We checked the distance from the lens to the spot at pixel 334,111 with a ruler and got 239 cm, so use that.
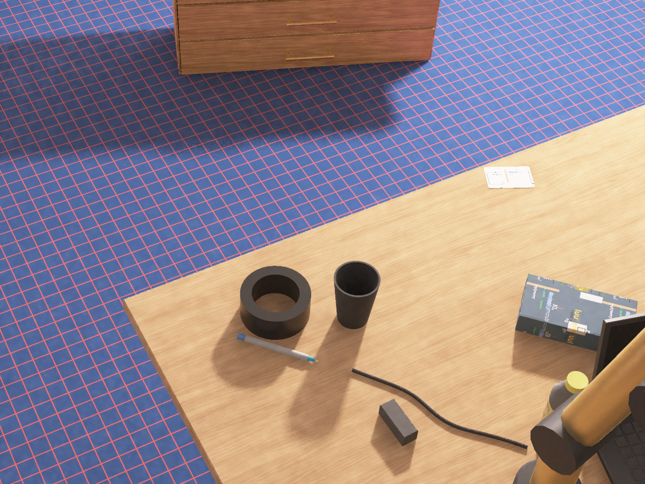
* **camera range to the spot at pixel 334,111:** 239 cm.
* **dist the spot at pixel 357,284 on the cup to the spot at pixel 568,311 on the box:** 25 cm.
